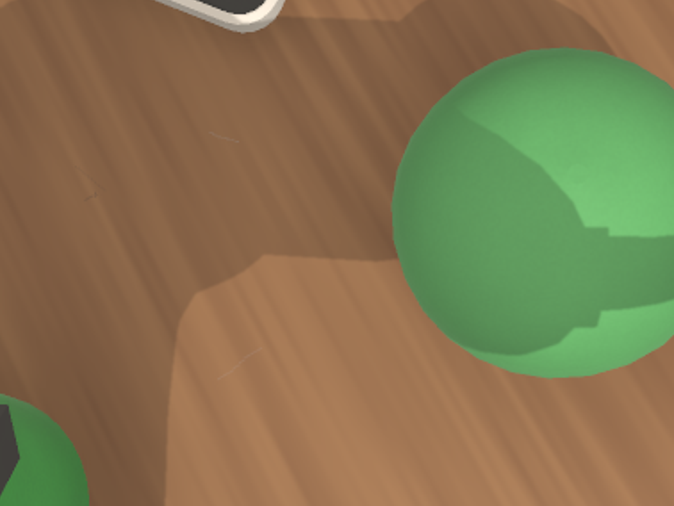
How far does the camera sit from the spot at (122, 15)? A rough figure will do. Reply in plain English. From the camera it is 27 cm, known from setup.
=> The spot at (122, 15) is at a depth of 27 cm.
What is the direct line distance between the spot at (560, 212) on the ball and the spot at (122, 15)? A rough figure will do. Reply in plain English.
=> The 3D distance between the spot at (560, 212) on the ball and the spot at (122, 15) comes to 16 cm.
